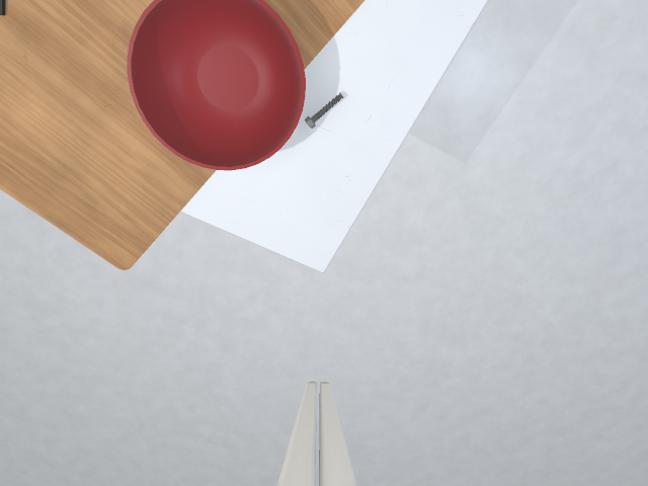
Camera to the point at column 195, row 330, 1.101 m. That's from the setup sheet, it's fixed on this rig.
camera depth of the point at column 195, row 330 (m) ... 1.101
